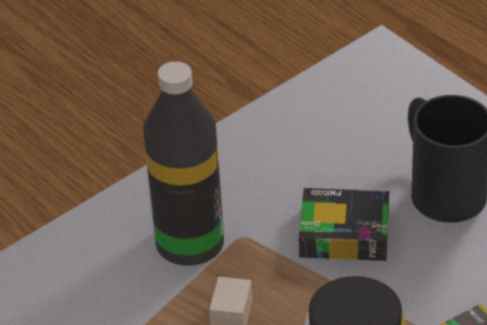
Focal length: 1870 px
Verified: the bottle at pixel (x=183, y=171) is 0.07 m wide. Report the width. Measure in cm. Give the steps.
Actual size = 7.0 cm, as given
Answer: 7.0 cm
